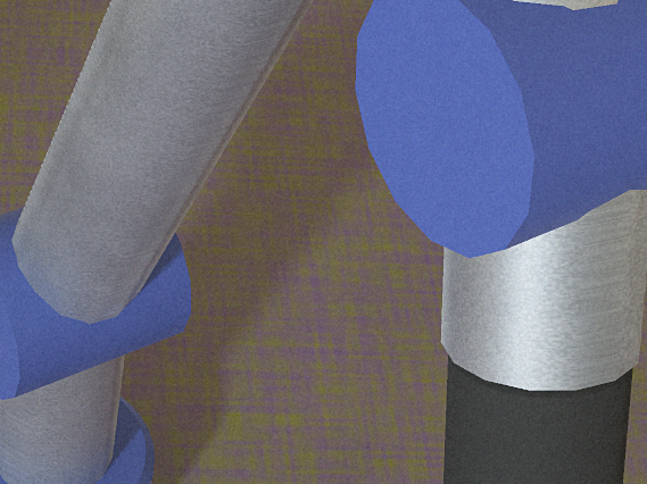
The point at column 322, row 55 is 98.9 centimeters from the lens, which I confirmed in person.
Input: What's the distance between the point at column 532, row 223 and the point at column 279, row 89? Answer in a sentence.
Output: I get 58.3 centimeters.
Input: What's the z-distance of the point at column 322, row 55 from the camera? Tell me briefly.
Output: Depth: 98.9 centimeters.
